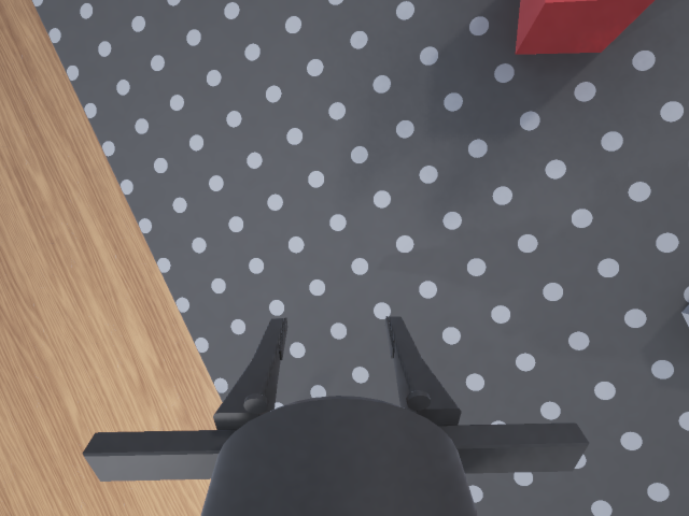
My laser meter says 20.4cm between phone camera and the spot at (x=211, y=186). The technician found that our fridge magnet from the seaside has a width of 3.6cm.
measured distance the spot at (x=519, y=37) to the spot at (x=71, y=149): 164.3cm
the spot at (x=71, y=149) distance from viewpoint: 132.2cm
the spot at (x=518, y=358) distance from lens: 17.9cm
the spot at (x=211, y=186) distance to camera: 20.4cm
